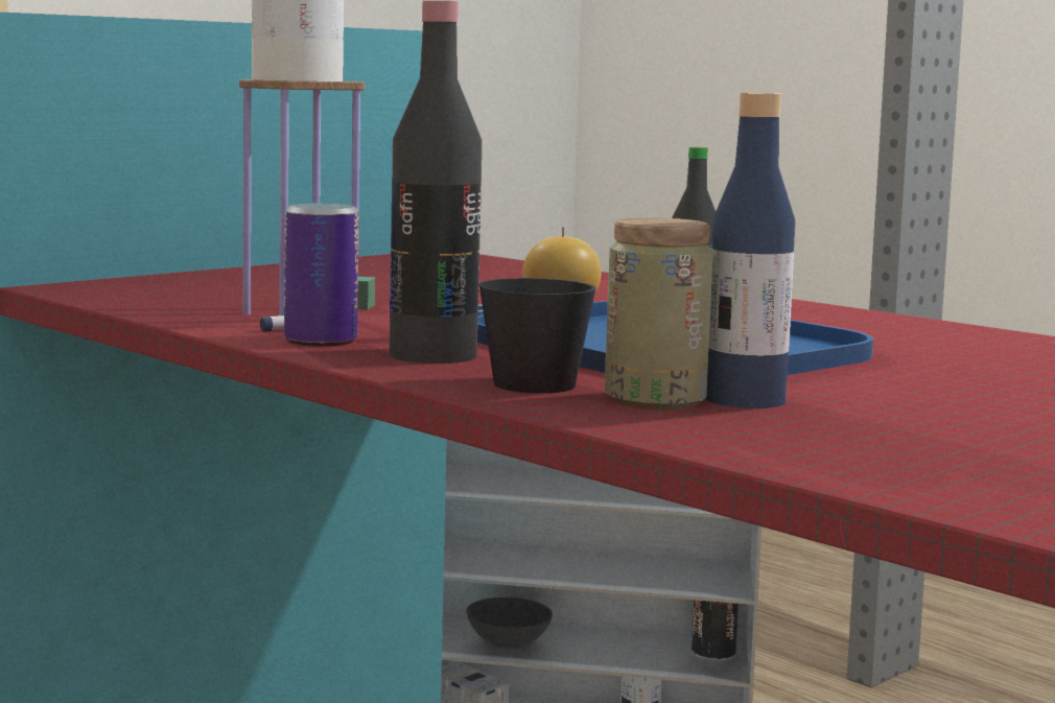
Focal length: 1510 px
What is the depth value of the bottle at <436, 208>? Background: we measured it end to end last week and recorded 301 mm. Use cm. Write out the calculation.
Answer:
True span ≈ 30.1 cm (as stated)
Endpoints: (432, 363), (440, 0)
Span in pixels = √((440 − 432)² + (363 − 0)²) = 363 px
Depth = focal length × true span / span in pixels = 1510 × 30.1 / 363 = 125.2 cm
